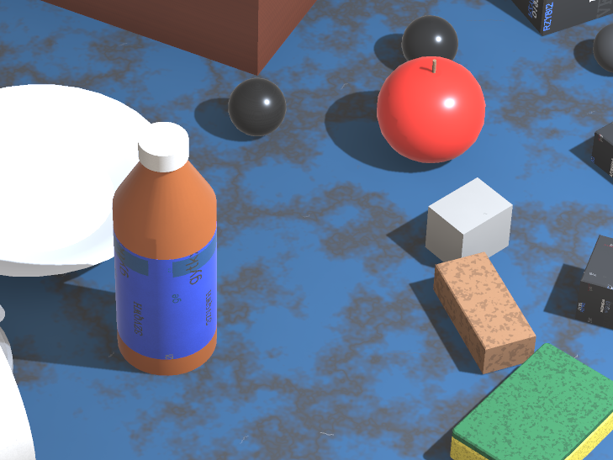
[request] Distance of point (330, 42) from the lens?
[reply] Close to 190 cm.
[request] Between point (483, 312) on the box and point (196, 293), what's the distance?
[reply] About 19 cm, straight-line.
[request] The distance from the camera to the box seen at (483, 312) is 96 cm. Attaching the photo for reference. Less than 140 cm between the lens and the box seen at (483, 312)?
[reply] Yes
